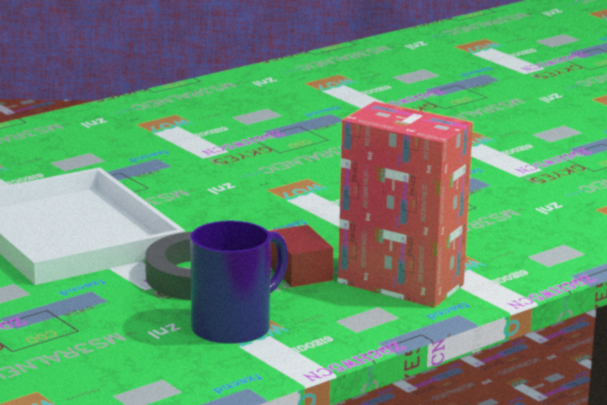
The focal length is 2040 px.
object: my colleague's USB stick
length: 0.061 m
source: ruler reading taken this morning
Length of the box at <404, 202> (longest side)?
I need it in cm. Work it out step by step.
Depth ~ 193.9 cm
Endpoints: (397, 297), (408, 108)
Apparent size = sqrt((408 - 397)**2 + (297 - 108)**2) = 189 px
True size = depth * apparent size / focal length = 193.9 * 189 / 2040 = 18.0 cm
